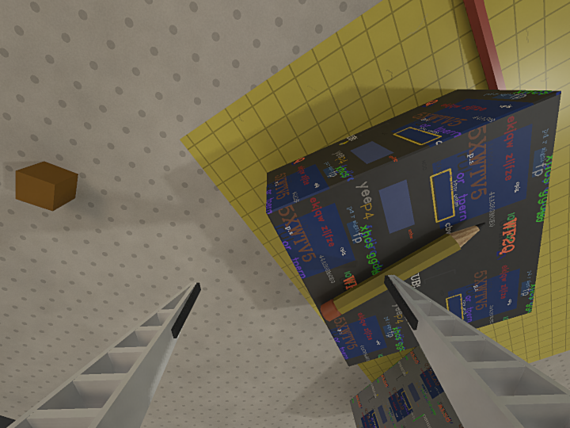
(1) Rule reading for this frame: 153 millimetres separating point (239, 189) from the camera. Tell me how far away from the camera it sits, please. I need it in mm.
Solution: 153
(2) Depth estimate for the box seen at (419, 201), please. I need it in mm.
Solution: 102
